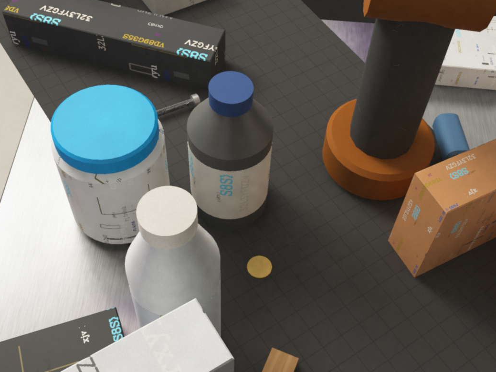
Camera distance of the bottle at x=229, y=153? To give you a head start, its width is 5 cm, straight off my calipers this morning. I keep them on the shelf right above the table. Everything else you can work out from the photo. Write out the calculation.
Real size ≈ 5.0 cm (as stated)
Edges: (188, 150), (271, 150)
Size in pixels = 271 - 188 = 83 px
Focal length ≈ 650 px
Depth = focal length * real size / size in pixels = 650 * 5.0 / 83 = 39.2 cm
